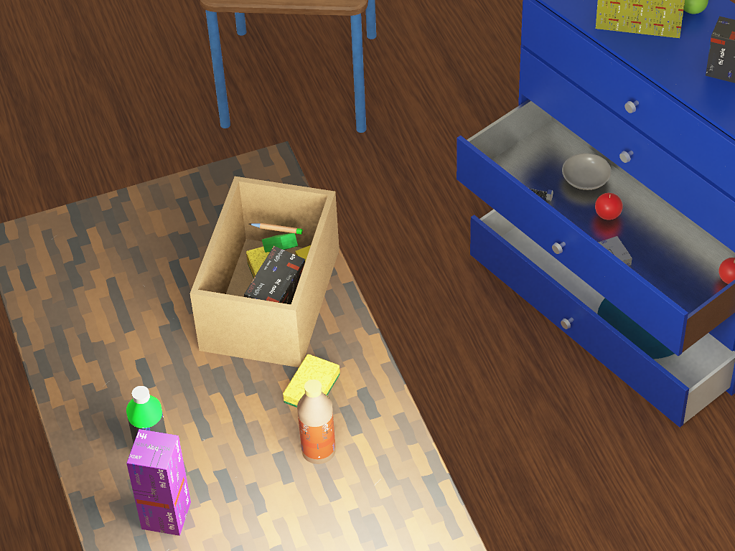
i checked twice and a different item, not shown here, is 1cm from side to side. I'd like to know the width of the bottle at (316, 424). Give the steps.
Distance ≈ 328.7 cm
Edge pixels: (298, 423), (333, 420)
Apparent size = sqrt((333 - 298)^2 + (423 - 420)^2) = 35 px
Focal length ≈ 1870 px
Physical size = distance * apparent size / focal length = 328.7 * 35 / 1870 = 6.2 cm
